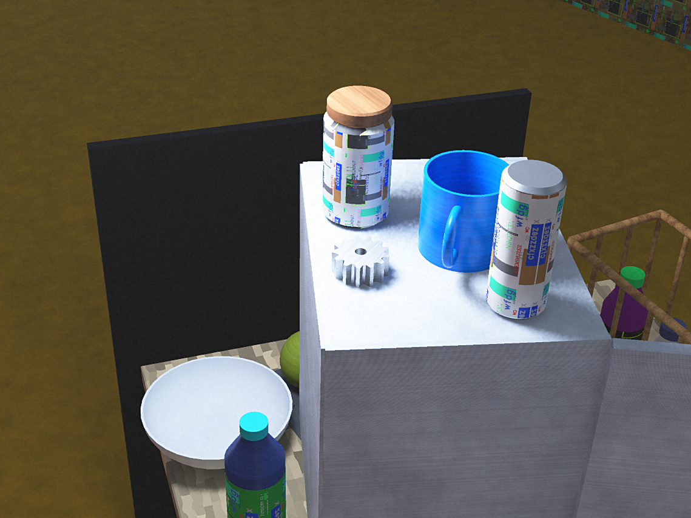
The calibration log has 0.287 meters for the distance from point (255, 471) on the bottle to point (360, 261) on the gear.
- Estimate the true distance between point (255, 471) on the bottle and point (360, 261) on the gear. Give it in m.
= 0.287
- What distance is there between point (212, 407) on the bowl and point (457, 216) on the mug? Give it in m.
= 0.553
